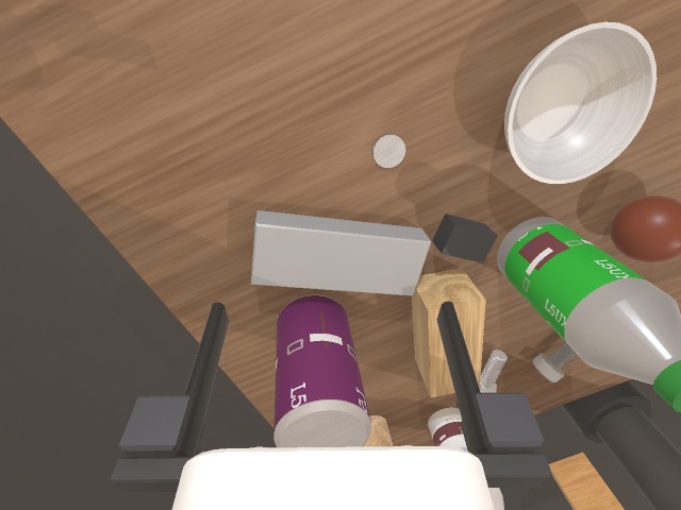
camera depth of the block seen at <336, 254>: 29.1 centimetres
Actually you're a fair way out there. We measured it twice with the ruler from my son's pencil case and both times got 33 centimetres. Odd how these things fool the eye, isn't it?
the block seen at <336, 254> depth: 33 centimetres
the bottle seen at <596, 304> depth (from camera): 27.4 centimetres
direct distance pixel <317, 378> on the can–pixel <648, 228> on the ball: 31.8 centimetres
